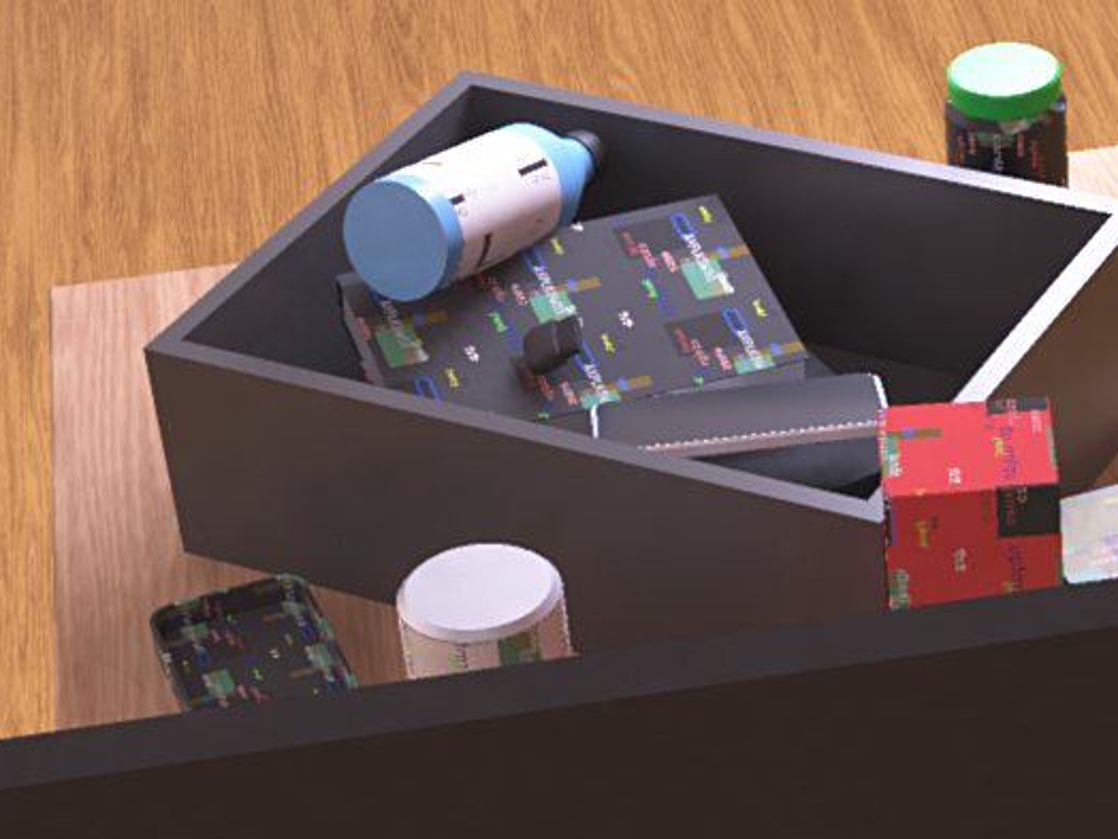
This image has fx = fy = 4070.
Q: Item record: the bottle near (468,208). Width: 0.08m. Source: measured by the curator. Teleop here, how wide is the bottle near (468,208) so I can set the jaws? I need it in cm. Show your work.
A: Real size ≈ 8.0 cm (as stated)
There's nothing to calculate: the width is 8.0 cm.
